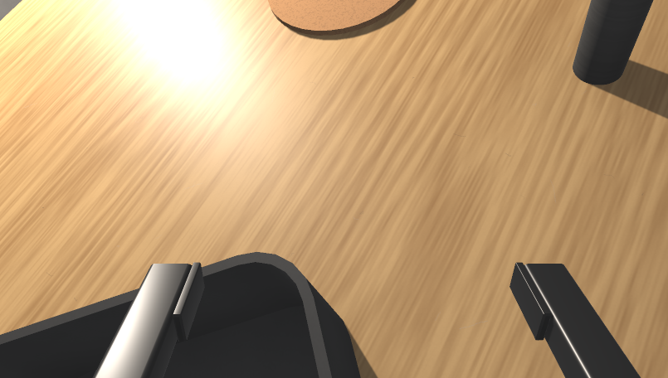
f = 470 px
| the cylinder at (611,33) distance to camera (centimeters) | 20.4 |
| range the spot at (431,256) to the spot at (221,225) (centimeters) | 10.7 |
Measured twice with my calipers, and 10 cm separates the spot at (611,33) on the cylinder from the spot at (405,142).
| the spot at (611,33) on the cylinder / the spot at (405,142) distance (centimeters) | 10 |
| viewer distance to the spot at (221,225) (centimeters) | 23.8 |
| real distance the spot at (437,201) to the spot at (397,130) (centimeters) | 4.6 |
